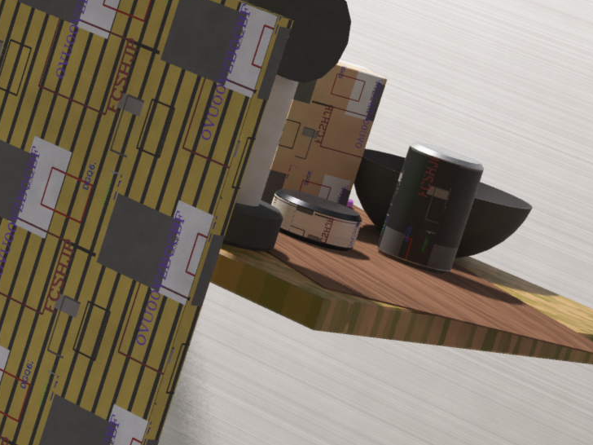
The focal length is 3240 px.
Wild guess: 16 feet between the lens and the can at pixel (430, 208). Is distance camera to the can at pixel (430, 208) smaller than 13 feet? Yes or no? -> Yes
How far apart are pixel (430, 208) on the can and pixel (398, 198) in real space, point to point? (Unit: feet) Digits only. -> 0.1
